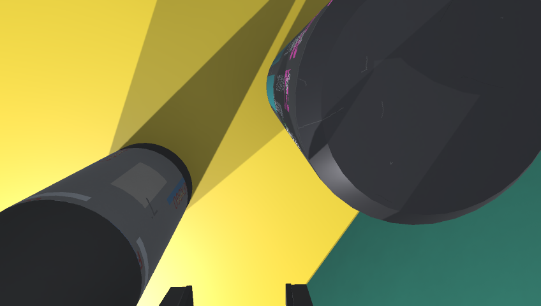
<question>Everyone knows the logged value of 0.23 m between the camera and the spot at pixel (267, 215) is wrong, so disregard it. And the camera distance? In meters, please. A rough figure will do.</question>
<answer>Roughly 0.2 m.</answer>
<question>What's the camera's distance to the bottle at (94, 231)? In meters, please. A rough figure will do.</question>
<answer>Roughly 0.09 m.</answer>
